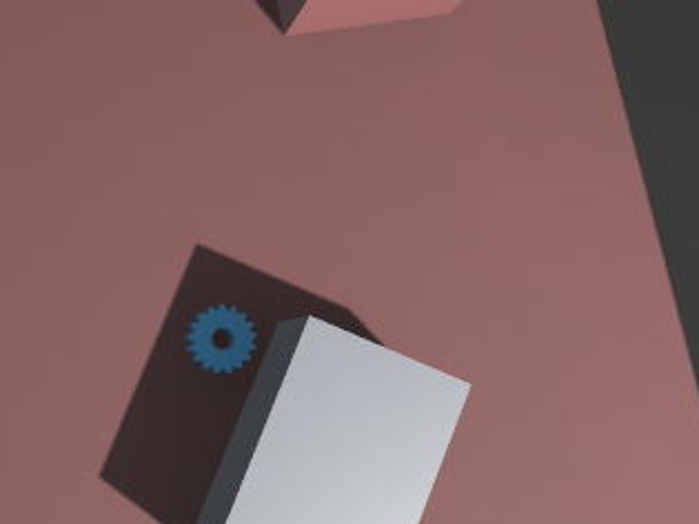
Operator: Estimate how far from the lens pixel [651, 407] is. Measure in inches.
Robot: 16.3
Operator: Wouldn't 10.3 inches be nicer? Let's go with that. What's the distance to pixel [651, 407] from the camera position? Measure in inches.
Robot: 16.3
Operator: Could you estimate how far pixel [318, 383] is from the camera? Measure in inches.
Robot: 13.1
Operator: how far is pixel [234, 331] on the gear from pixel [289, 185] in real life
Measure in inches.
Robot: 2.1
